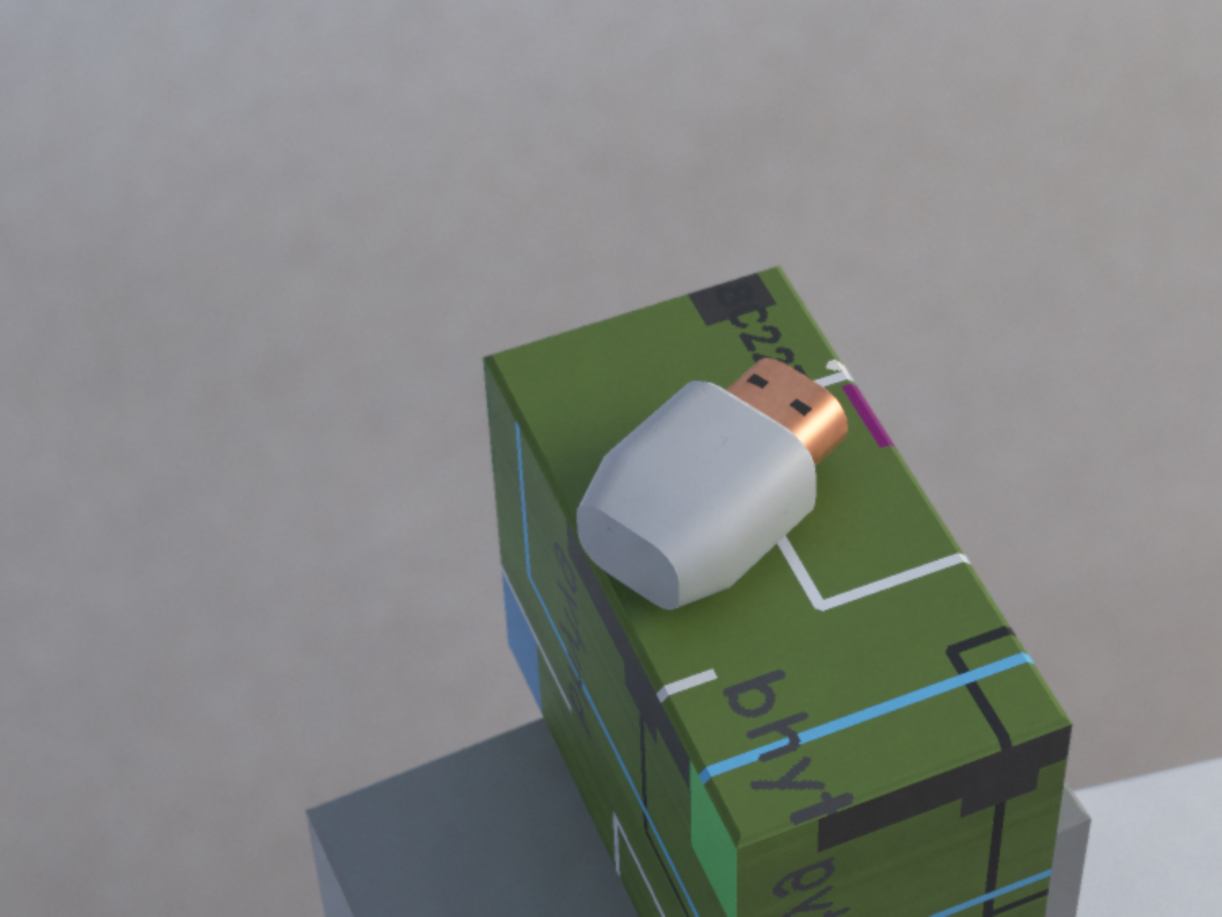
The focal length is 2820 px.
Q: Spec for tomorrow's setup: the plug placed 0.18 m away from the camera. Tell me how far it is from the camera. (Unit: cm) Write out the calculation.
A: Actual span ≈ 2.8 cm
Edge pixels: (612, 573), (814, 383)
Apparent span = √((814 − 612)² + (573 − 383)²) = 277 px
Distance = focal length × actual span / apparent span = 2820 × 2.8 / 277 = 28.5 cm
